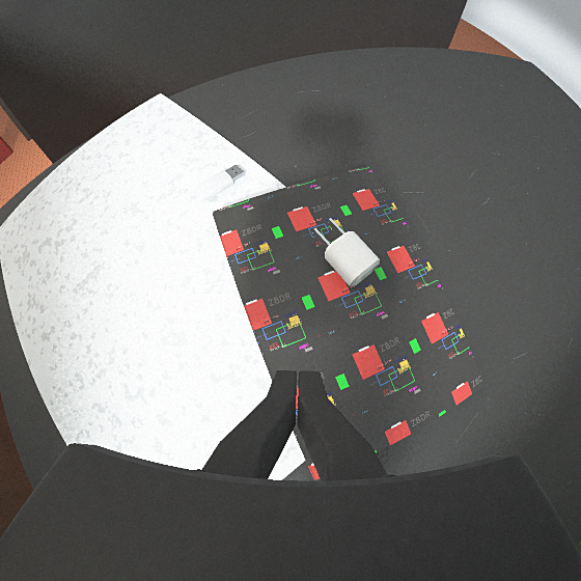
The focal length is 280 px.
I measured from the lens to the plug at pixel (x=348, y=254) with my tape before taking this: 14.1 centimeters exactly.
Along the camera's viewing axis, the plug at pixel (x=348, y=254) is 14.1 centimeters out.
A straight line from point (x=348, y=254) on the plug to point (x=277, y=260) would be 4 centimeters long.
